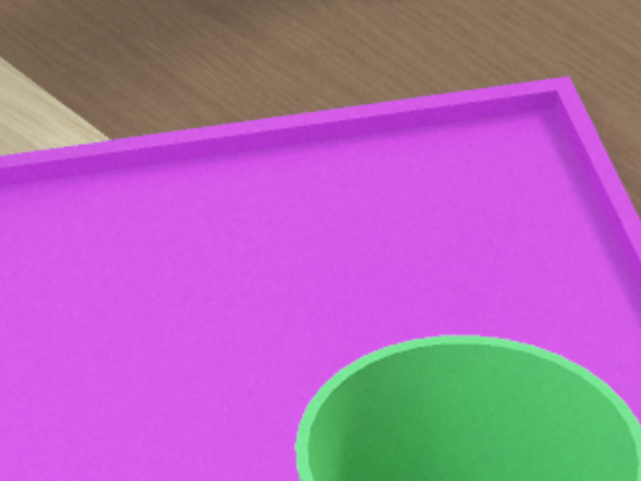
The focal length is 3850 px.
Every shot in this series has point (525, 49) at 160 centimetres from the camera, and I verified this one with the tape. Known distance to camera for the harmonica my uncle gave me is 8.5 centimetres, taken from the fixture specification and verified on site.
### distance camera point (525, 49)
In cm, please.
160

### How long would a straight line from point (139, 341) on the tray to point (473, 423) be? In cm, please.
17.4

